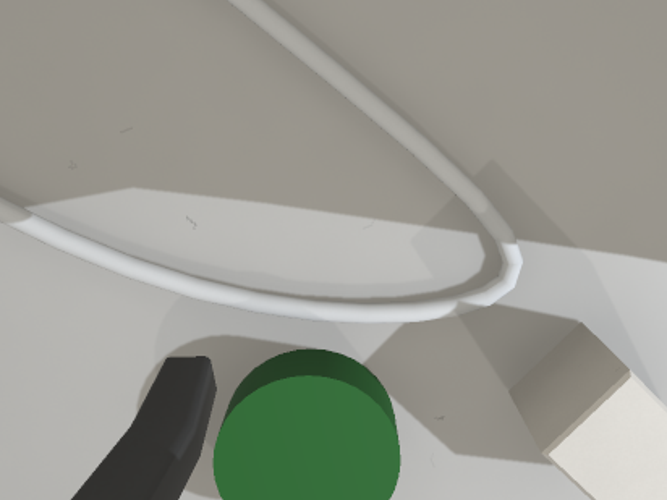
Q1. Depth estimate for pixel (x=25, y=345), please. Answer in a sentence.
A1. Seen from the camera, pixel (x=25, y=345) lies at a depth of 0.229 m.

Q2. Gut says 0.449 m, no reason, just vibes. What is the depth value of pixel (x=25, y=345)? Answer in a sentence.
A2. Pixel (x=25, y=345) is at a depth of 0.229 m.

